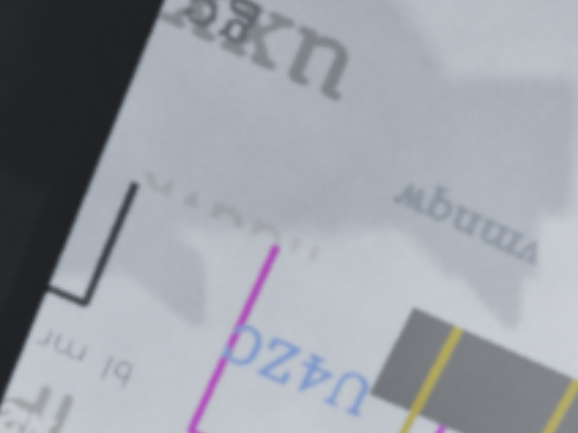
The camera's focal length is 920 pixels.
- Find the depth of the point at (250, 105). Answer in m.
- 0.154 m
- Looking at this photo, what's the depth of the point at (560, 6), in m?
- 0.143 m
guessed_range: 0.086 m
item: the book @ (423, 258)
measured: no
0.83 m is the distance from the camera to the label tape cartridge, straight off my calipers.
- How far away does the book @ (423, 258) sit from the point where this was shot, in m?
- 0.158 m
